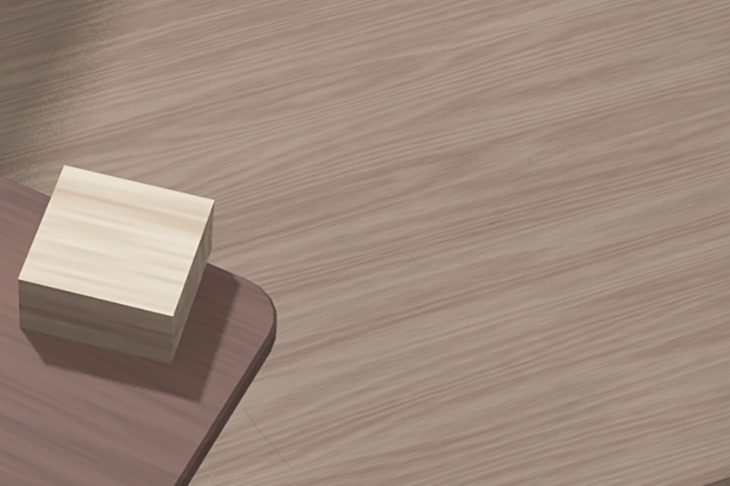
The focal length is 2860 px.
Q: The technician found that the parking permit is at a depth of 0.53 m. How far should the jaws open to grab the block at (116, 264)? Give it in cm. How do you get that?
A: Distance from the camera ≈ 71.6 cm
Opposite edges: (33, 243), (198, 283)
Size in pixels = √((198 − 33)² + (283 − 243)²) = 170 px
True size = distance from the camera × size in pixels ÷ focal length = 71.6 × 170 ÷ 2860 = 4.3 cm
